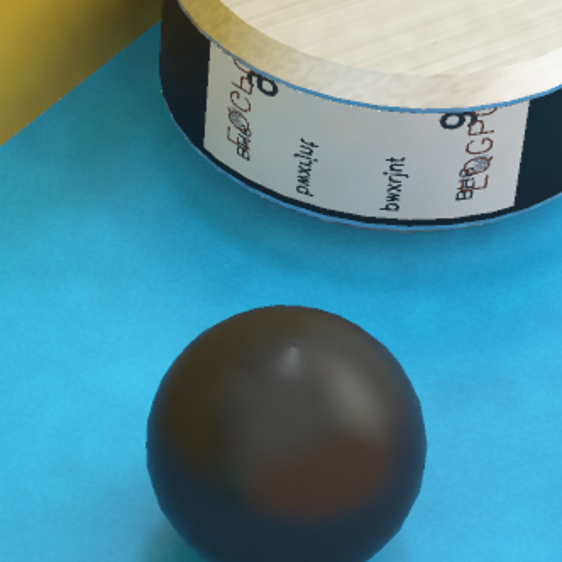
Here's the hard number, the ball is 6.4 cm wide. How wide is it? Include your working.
Real size ≈ 6.4 cm (from the question)
No estimate is needed, so the answer is 6.4 cm.
